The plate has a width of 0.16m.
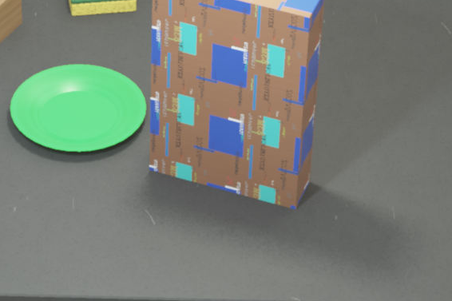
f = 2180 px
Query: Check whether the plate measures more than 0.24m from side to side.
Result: no
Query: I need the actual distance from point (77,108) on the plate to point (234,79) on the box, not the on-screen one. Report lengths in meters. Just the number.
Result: 0.28
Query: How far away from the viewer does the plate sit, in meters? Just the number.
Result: 2.62
